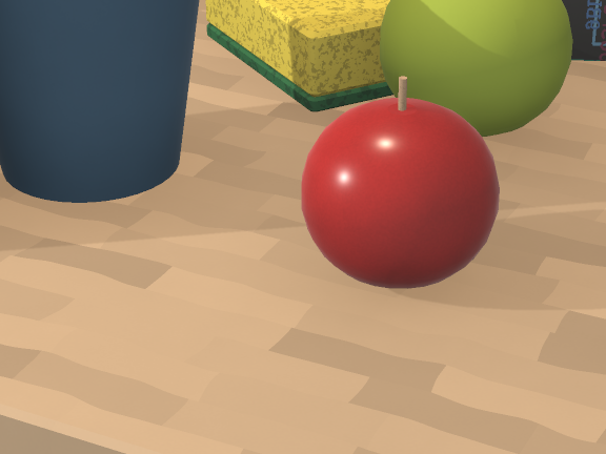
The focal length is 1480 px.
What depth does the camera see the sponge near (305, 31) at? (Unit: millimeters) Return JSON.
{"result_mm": 573}

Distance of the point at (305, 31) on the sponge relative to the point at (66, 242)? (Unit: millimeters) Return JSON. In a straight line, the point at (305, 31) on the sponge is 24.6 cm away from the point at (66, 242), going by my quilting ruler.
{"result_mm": 246}

